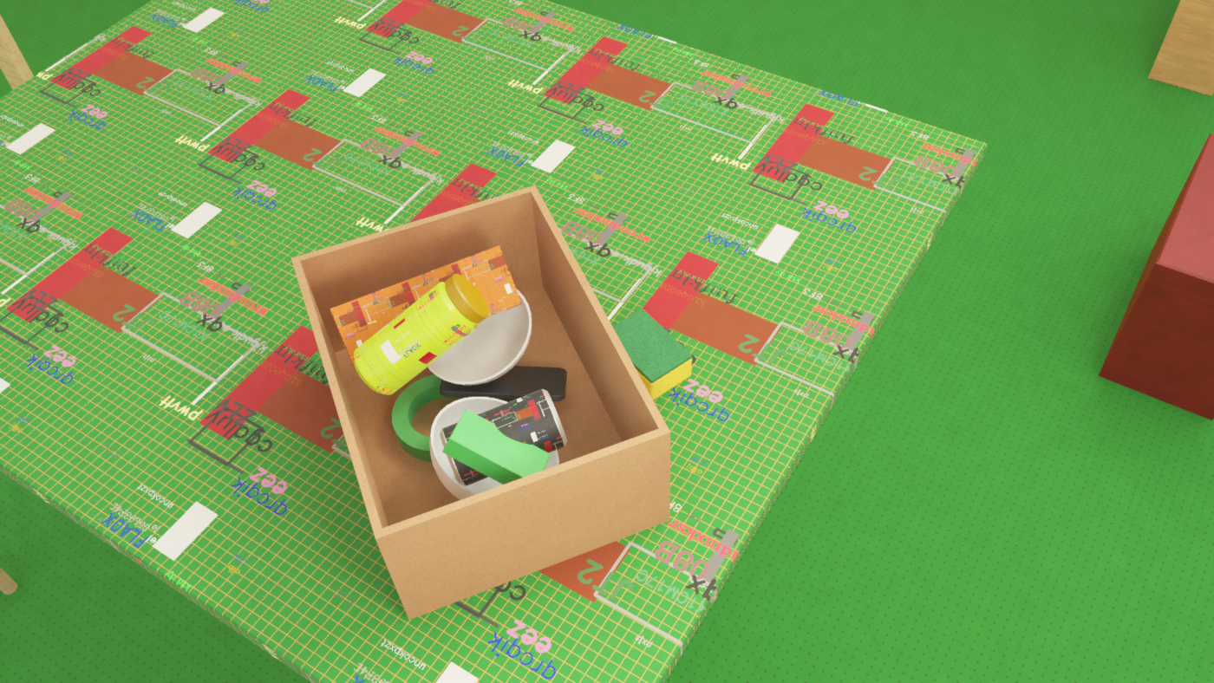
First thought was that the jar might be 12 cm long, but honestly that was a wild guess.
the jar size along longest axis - 15 cm.
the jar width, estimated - 6 cm.
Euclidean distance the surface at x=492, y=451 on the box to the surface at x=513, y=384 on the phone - 19 cm.
